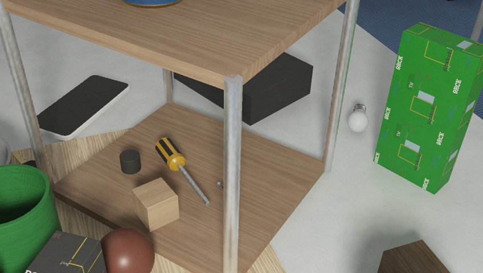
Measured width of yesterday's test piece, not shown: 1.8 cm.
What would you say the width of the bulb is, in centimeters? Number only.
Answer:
2.6
